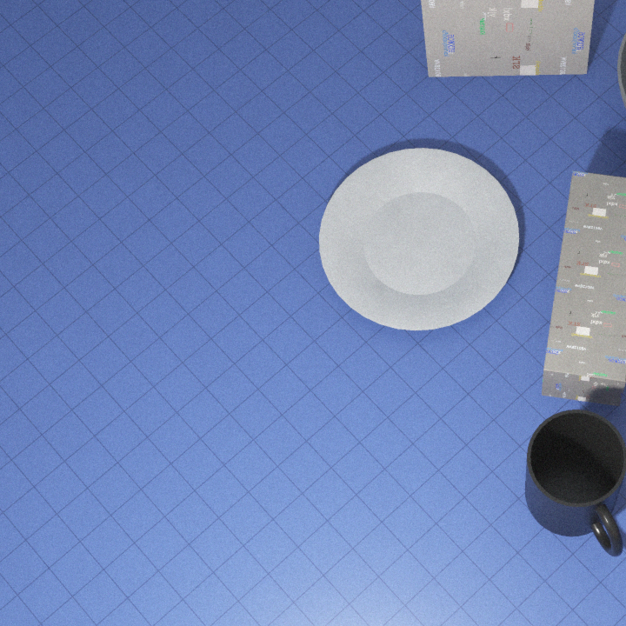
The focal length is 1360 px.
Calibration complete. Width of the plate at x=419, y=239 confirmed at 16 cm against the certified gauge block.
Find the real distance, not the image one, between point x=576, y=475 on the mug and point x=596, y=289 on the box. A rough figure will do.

Roughly 14 cm

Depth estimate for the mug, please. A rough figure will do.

Roughly 103 cm

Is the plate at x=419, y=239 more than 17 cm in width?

No

